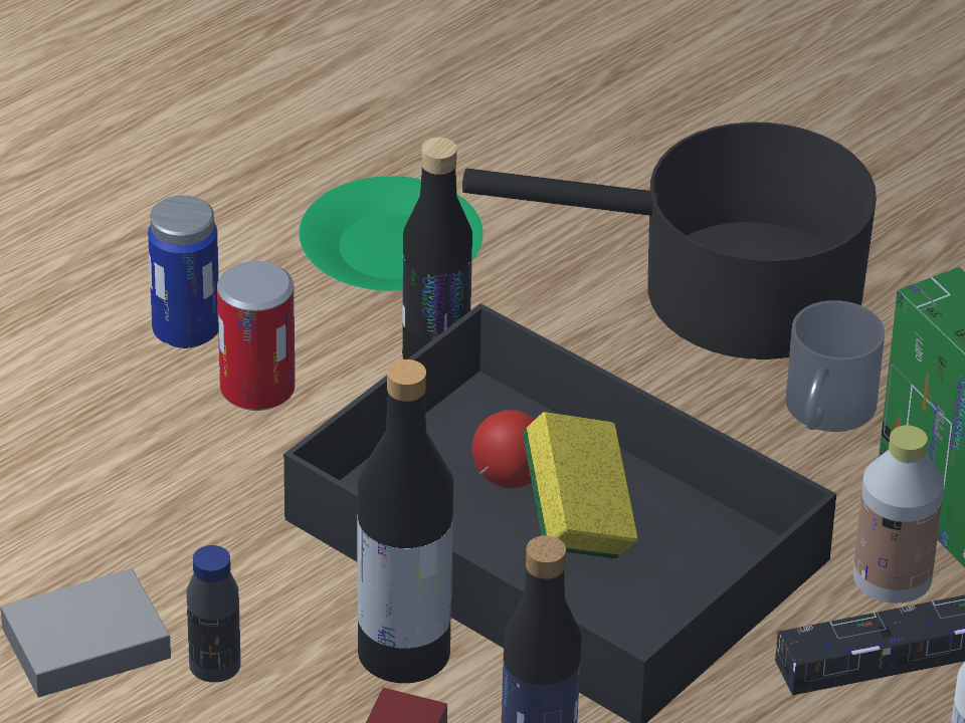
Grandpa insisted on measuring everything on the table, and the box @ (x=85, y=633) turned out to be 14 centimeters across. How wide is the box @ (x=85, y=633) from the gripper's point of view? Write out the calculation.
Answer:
True span = 14.0 cm (as stated)
Answer: 14.0 cm
